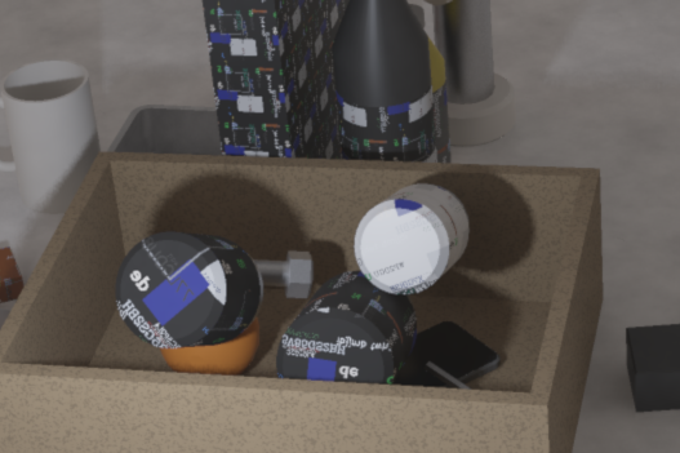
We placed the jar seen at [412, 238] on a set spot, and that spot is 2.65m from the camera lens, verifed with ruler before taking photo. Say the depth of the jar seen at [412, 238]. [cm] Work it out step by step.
Depth ≈ 265.0 cm (from the question)
So the depth is 265.0 cm.
